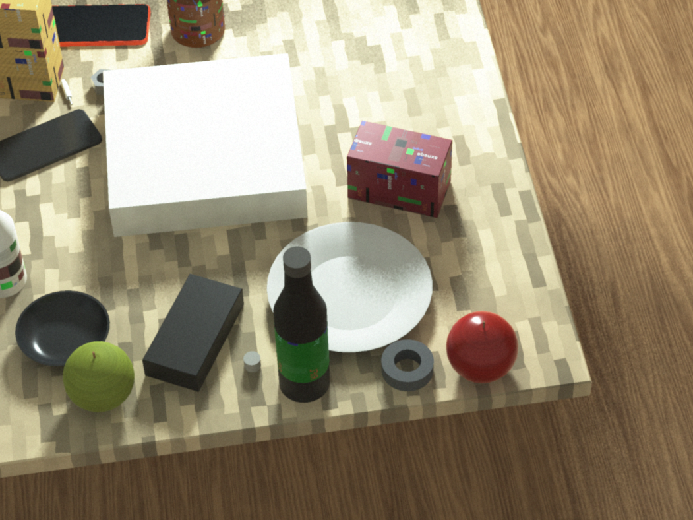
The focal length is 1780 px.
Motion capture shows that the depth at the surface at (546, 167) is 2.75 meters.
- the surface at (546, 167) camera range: 2.75 meters
